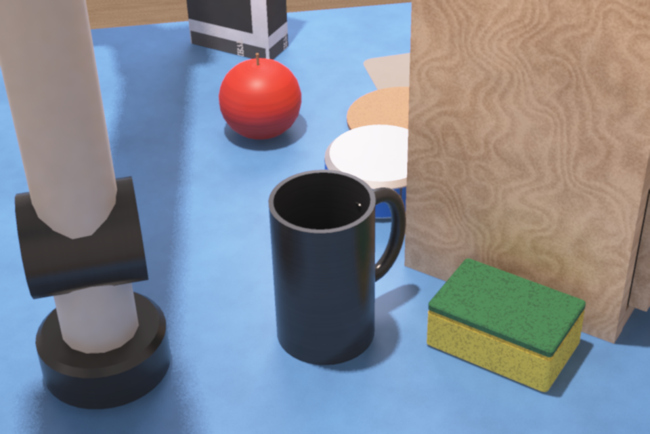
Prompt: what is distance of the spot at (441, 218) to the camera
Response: 744 mm.

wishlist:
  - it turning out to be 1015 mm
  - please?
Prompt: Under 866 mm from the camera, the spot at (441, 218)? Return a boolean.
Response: True

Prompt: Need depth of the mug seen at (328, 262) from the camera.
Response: 660 mm.

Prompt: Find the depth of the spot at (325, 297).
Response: 676 mm.

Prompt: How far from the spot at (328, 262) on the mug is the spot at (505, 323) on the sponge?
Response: 118 mm.

